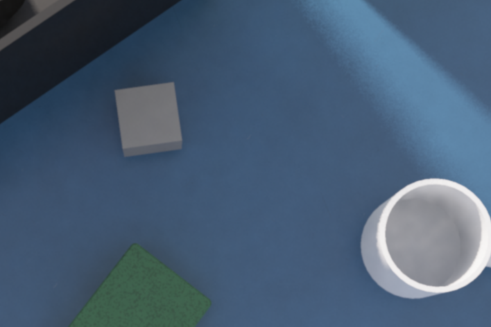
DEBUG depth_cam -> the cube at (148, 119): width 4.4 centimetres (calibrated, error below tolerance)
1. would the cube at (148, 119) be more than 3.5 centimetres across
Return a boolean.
true
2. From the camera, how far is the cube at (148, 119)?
around 111 centimetres
